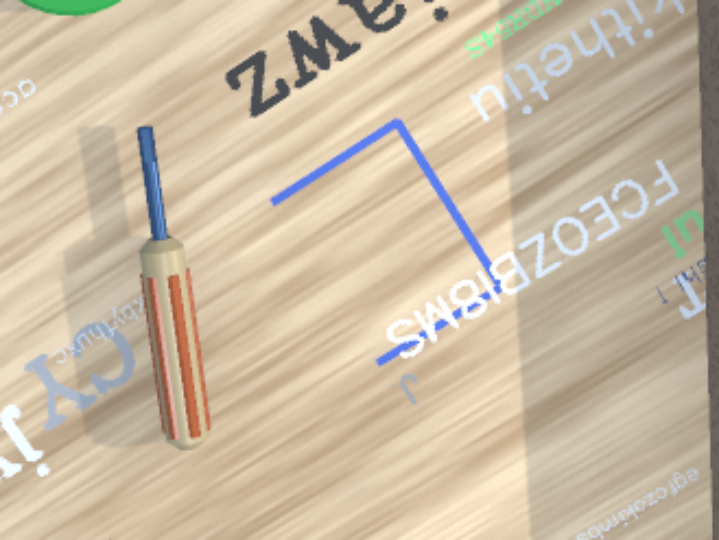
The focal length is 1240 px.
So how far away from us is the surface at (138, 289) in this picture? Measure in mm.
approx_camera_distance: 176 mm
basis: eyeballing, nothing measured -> Its depth is about 365 millimeters.
